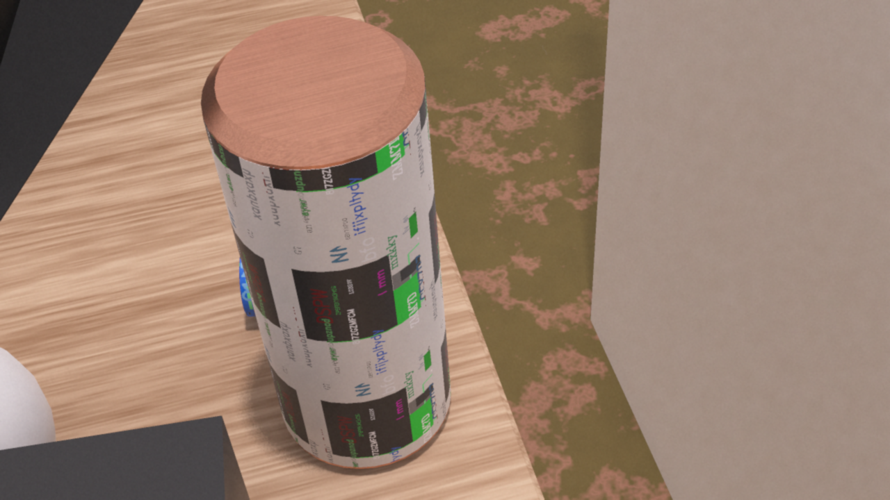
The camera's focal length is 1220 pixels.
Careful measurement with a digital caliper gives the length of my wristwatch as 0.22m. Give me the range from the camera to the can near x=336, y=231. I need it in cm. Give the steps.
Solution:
True size ≈ 5.1 cm
Edge pixels: (239, 250), (438, 234)
Size in pixels = √((438 − 239)² + (250 − 234)²) = 200 px
Distance = focal length × true size ÷ size in pixels = 1220 × 5.1 ÷ 200 = 31.1 cm
